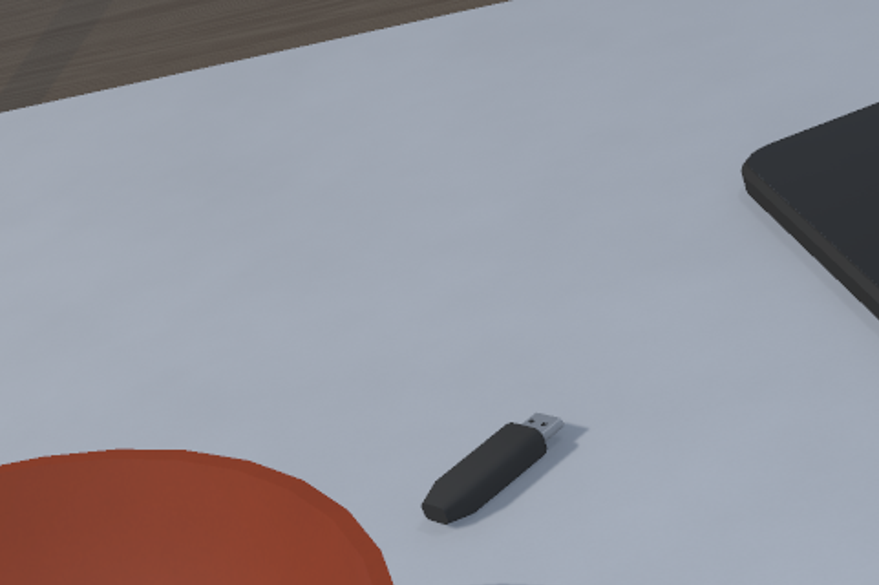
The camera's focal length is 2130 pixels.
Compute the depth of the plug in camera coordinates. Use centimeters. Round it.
42 centimeters
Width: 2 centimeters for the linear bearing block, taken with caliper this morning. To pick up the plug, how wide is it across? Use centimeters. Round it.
1 centimeter
